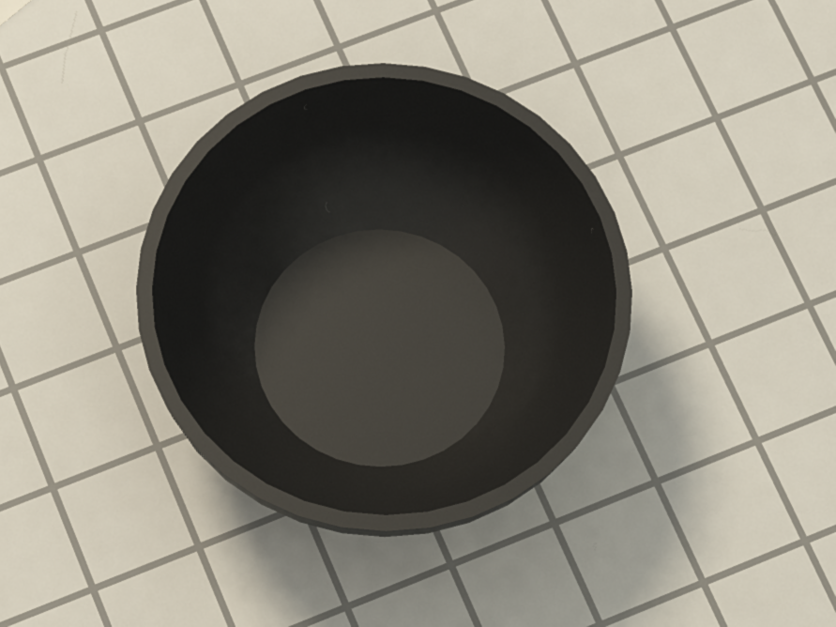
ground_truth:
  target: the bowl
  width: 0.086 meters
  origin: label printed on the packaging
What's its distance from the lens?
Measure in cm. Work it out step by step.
Actual size = 8.6 cm (your figure)
Edge pixels: (213, 127), (554, 468)
Size in pixels = √((554 − 213)² + (468 − 127)²) = 482 px
Focal length ≈ 3300 px
Depth = focal length × actual size ÷ size in pixels = 3300 × 8.6 ÷ 482 = 58.9 cm
